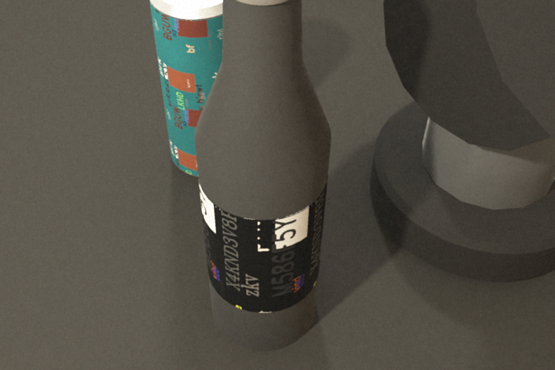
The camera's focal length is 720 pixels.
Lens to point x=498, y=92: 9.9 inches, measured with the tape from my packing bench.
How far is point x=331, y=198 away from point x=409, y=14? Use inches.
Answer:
4.5 inches.
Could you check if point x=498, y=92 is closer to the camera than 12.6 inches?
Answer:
Yes.
